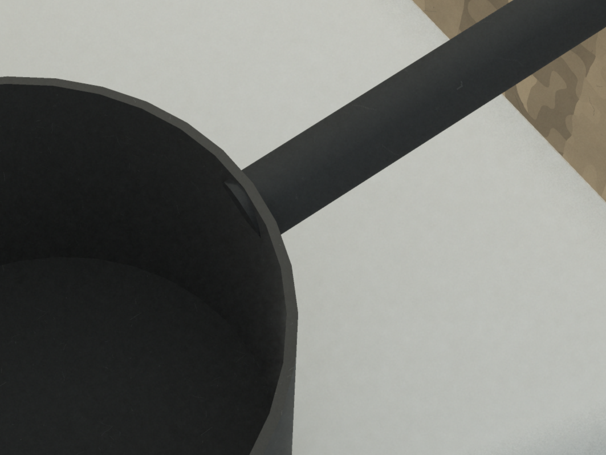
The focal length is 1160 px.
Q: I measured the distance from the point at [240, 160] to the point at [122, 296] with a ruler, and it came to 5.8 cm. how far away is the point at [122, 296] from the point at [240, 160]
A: I'll go with the given 5.8 cm.
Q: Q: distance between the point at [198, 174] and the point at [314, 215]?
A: I get 7.4 cm.
